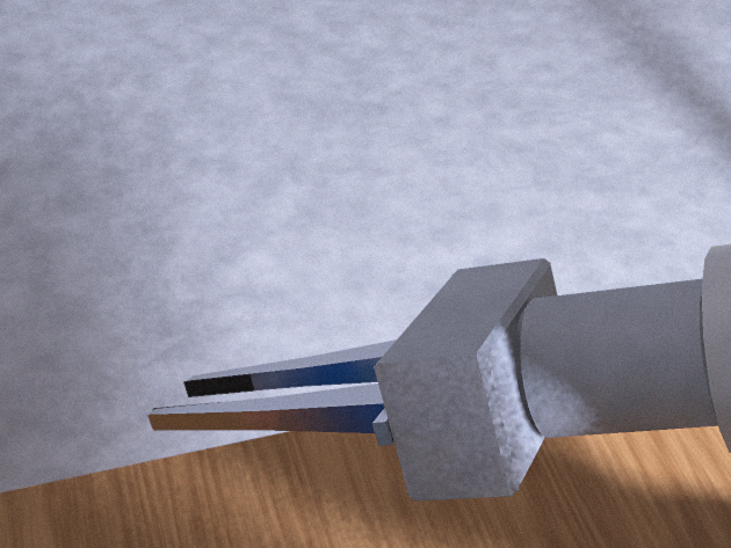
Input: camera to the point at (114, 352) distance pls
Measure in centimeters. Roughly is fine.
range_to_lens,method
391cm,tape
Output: 391cm
